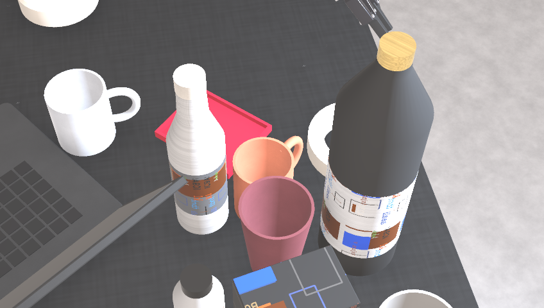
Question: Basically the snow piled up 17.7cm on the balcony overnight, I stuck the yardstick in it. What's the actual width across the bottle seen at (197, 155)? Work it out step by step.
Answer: Distance ≈ 76.3 cm
Edges: (167, 150), (225, 147)
Apparent span = √((225 - 167)² + (150 - 147)²) = 58 px
Focal length ≈ 760 px
Real span = distance × apparent span / focal length = 76.3 × 58 / 760 = 5.8 cm
